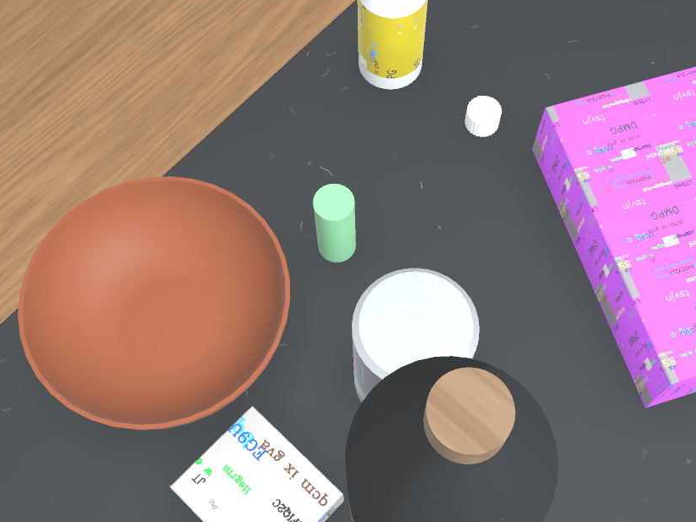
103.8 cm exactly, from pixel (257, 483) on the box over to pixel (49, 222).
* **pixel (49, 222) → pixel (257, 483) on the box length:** 103.8 cm.
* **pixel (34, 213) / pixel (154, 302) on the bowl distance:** 95.3 cm.
